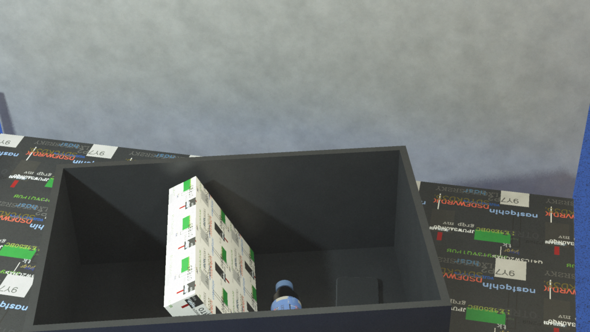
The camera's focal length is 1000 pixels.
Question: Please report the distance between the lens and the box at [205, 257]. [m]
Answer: 1.58

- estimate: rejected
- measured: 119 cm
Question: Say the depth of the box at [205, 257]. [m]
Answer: 1.19

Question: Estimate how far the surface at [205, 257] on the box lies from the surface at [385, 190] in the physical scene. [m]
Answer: 0.28

